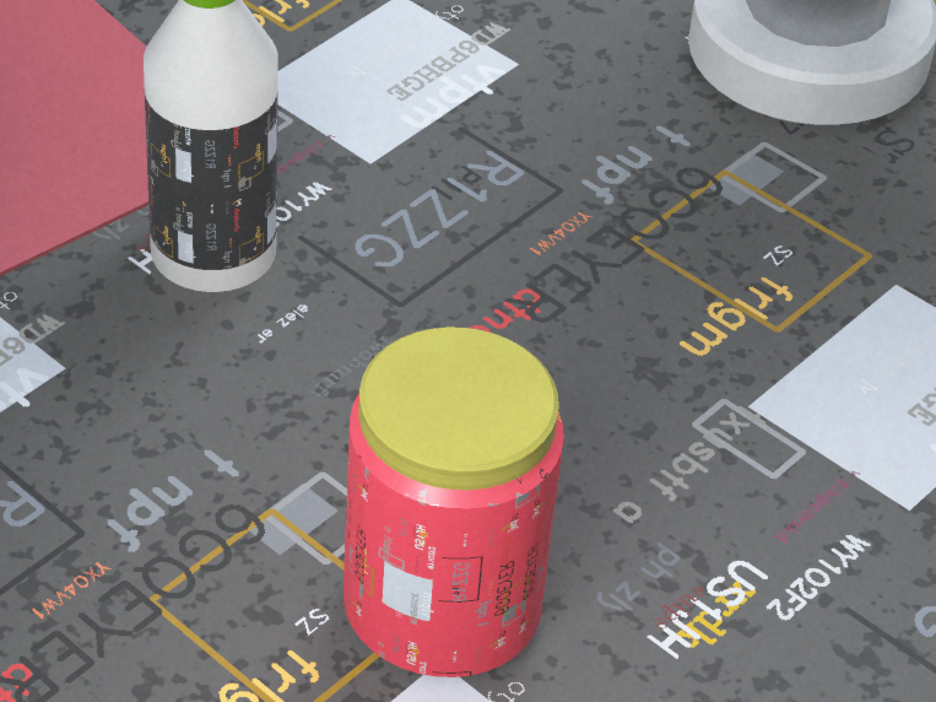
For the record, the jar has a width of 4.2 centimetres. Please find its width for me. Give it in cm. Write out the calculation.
True size ≈ 4.2 cm (as stated)
There's nothing to calculate: the width is 4.2 cm.
